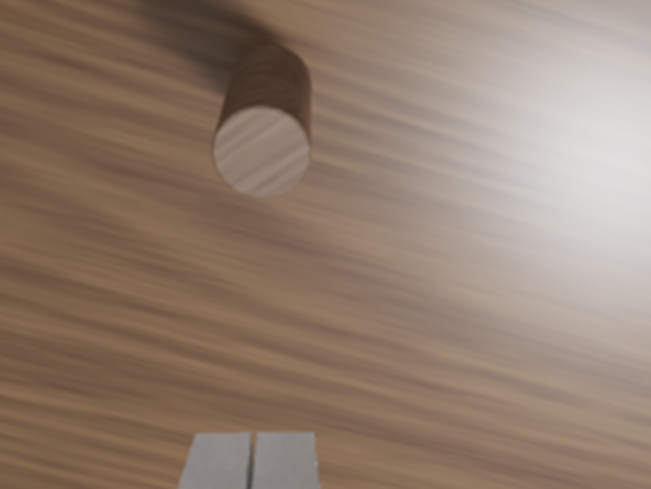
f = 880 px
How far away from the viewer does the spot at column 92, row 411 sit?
Around 31.4 cm.

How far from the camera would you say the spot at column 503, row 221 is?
28 cm from the camera.

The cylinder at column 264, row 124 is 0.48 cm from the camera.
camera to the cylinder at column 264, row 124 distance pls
That 0.48 cm doesn't fit this picture. I'd estimate 20.7 cm.

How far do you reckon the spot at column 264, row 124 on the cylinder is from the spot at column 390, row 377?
~13.1 cm

